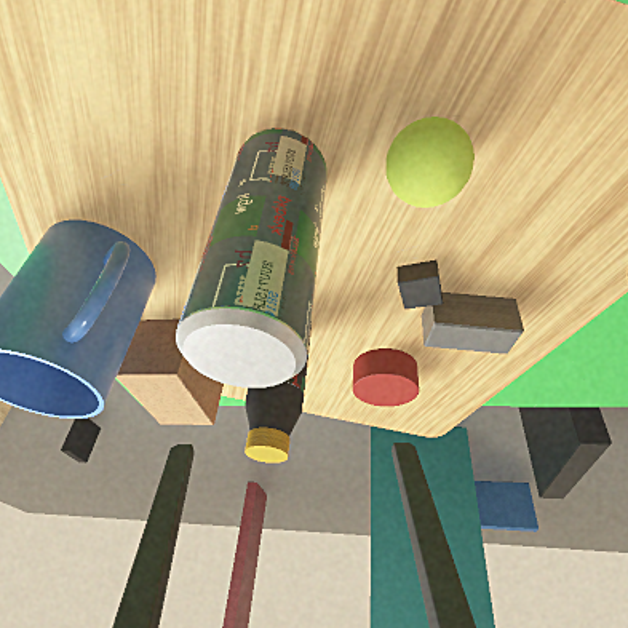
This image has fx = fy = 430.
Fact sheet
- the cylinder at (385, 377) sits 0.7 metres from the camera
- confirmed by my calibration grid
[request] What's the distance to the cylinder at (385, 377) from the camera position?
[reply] The z-distance from the camera to the cylinder at (385, 377) is 0.7 metres.
